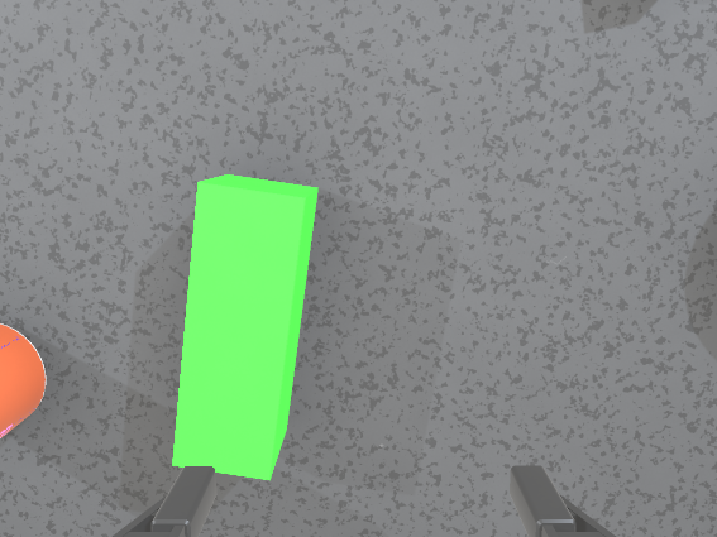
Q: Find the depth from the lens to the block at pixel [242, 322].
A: 10 inches
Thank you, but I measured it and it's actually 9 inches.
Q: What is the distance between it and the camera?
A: 9 inches
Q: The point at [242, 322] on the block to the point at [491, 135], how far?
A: 5 inches
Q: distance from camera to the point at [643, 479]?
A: 11 inches
